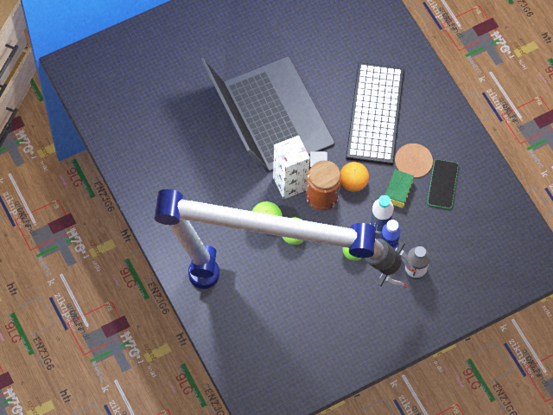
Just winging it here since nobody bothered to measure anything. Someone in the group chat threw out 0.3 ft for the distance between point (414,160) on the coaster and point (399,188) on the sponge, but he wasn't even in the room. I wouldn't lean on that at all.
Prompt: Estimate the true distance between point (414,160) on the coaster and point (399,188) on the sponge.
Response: 0.4 ft

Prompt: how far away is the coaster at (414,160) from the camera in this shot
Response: 14.7 ft

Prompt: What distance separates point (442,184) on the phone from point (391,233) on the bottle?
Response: 0.8 ft

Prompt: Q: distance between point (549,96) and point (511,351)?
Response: 2.9 ft

